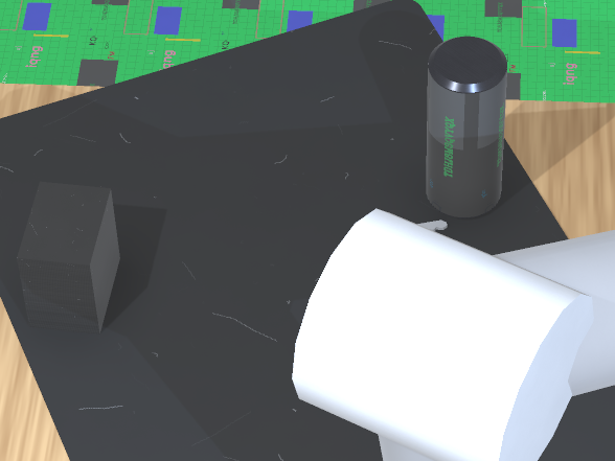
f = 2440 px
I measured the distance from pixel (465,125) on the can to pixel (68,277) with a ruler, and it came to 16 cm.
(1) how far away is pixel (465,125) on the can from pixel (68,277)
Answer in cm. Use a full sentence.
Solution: Measured point to point, pixel (465,125) on the can and pixel (68,277) are 16 cm apart.
